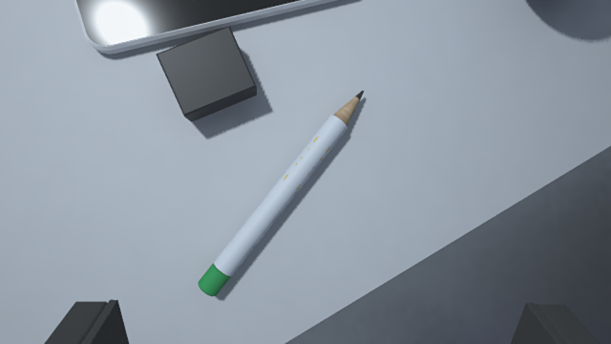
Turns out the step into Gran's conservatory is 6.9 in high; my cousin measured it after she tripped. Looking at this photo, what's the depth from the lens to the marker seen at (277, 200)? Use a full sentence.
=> The camera depth at the marker seen at (277, 200) is 7.6 in.
